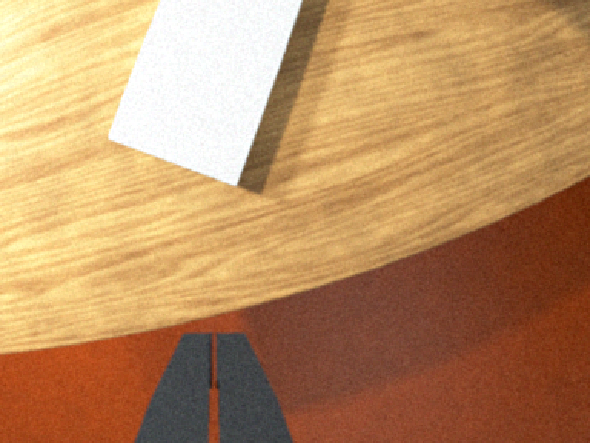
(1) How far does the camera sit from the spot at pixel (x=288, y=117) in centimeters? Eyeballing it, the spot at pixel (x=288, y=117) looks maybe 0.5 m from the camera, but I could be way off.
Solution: 38.6 centimetres
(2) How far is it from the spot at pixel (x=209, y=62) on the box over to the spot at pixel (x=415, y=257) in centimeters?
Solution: 108.5 centimetres
